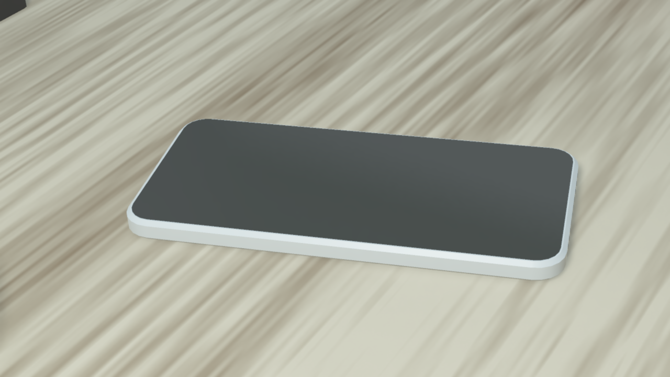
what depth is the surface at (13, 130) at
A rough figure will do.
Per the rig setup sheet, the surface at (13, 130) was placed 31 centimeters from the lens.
The answer is 31 centimeters.

